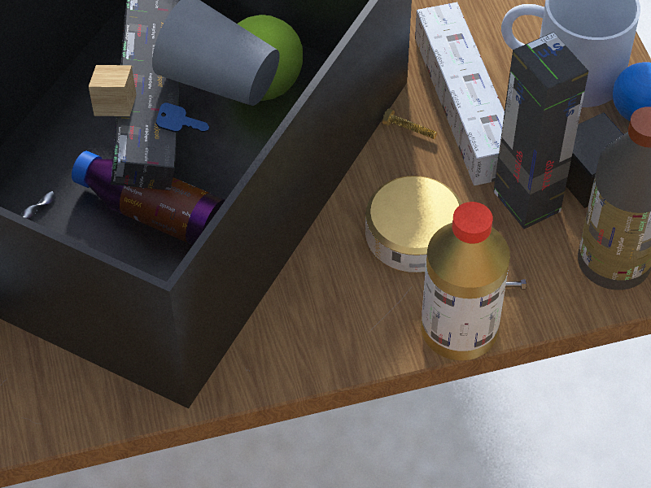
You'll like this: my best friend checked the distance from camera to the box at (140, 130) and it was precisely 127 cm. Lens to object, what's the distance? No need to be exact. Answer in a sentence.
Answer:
That's 127 cm.
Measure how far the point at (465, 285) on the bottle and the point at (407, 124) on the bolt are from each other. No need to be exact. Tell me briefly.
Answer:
Straight line: 27 cm.
